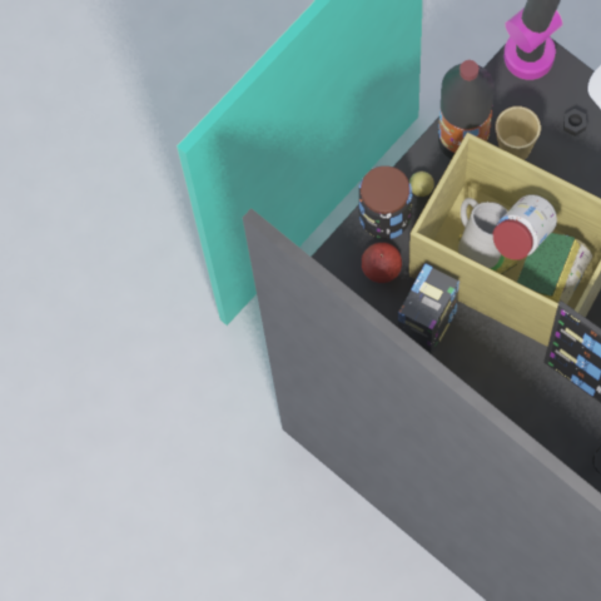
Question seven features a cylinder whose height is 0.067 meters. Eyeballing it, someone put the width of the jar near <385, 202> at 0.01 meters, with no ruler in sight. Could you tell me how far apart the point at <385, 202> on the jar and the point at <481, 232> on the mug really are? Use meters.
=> 0.18 meters.
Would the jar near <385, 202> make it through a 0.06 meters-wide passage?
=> No.
